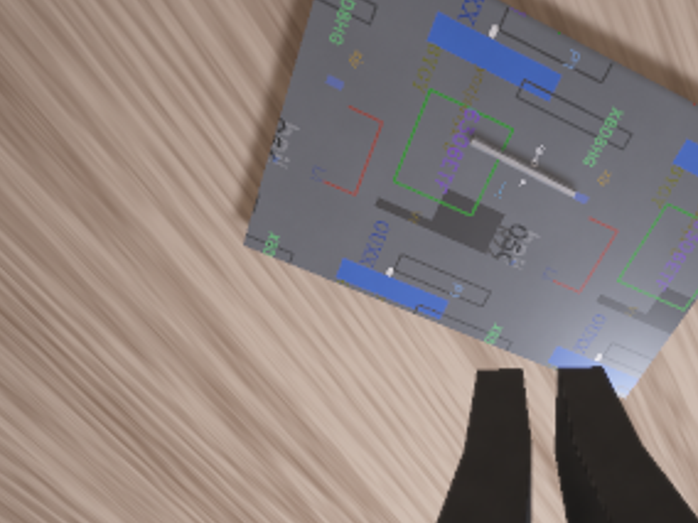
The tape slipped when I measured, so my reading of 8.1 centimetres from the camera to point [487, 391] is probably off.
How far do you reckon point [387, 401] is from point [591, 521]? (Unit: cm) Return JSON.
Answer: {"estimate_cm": 27.4}
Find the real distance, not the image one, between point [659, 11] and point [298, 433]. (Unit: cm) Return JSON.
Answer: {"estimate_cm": 31.4}
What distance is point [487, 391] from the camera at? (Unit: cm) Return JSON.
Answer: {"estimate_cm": 10.3}
